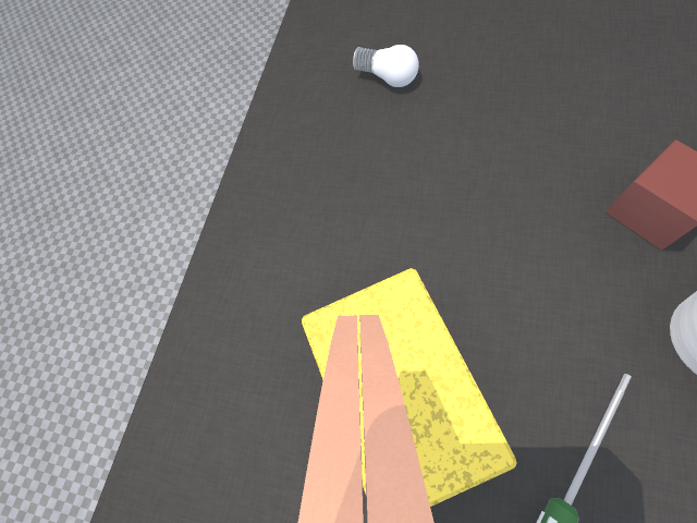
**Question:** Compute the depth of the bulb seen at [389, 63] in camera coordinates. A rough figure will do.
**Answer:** roughly 0.3m

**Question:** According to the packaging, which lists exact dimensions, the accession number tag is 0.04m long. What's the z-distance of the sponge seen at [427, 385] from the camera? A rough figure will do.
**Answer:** roughly 0.2m

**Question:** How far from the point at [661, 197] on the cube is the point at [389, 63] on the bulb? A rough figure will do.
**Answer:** roughly 0.2m

